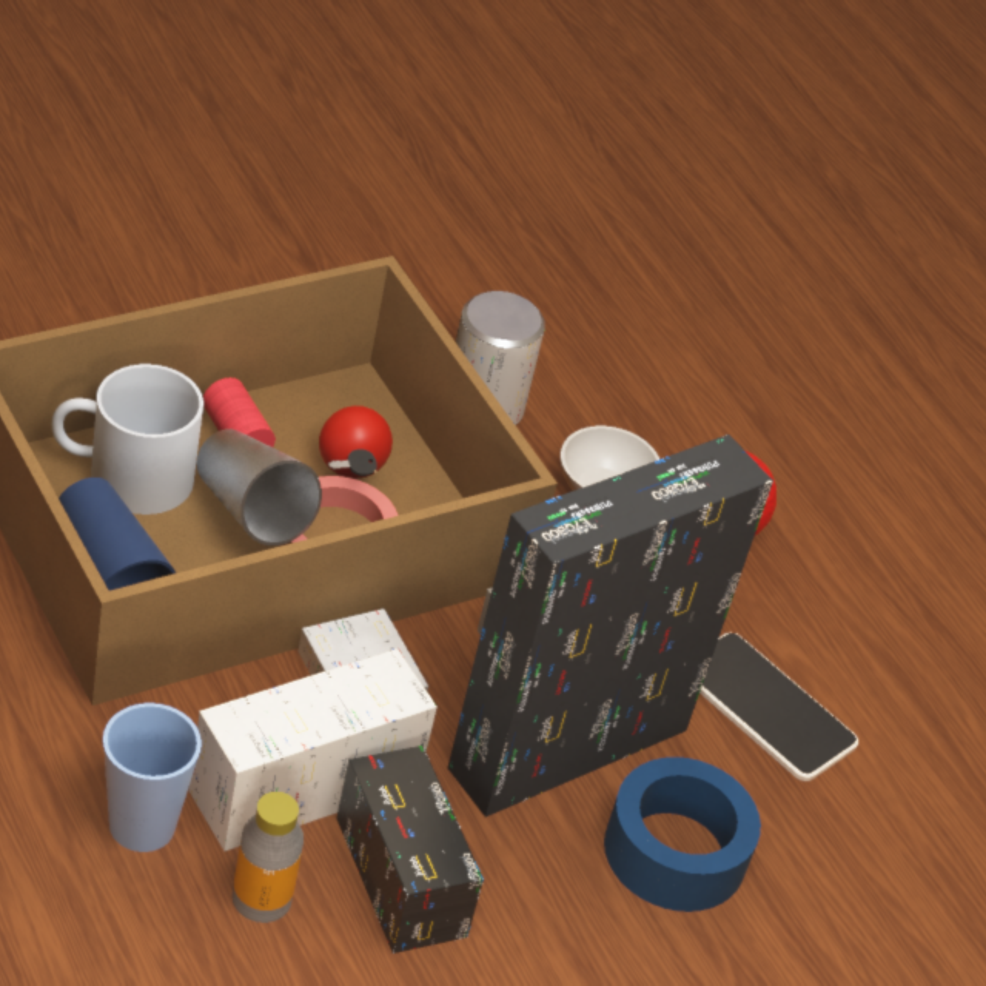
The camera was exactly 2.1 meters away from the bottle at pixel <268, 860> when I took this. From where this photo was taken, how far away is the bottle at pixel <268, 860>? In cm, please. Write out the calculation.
Distance from the camera ≈ 210.0 cm (given)
Answer: 210.0 cm
